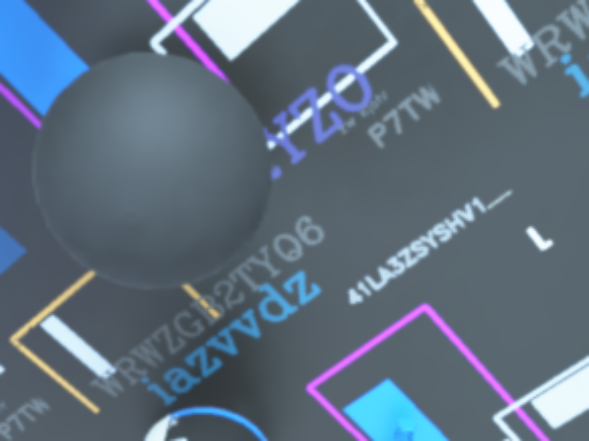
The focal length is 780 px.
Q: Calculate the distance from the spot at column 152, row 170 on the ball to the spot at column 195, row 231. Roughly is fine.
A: 2 centimeters
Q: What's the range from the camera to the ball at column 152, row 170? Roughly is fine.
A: 20 centimeters
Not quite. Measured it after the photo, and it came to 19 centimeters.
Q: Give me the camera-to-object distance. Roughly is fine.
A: 19 centimeters
